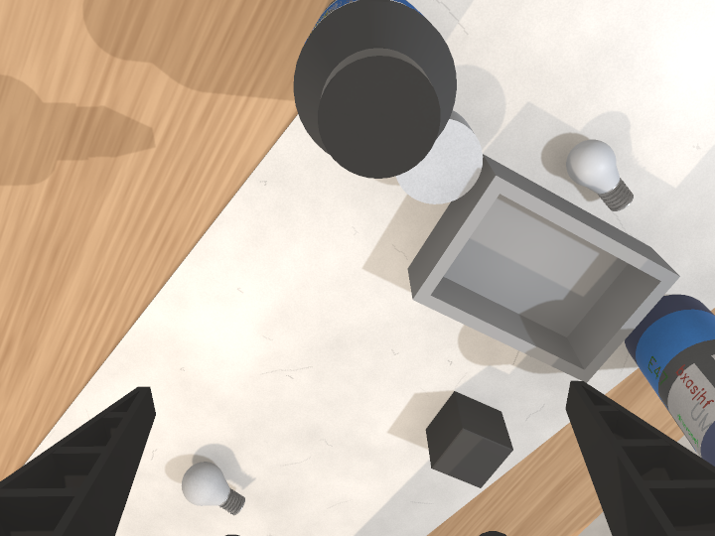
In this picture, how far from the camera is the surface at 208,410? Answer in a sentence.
The surface at 208,410 has a depth from the camera of 34.6 centimetres.
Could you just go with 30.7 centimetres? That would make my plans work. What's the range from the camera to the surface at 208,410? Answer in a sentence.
The camera sees the surface at 208,410 at a depth of 34.6 centimetres.
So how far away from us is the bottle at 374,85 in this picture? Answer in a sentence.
The bottle at 374,85 sits 14.7 centimetres from the camera.
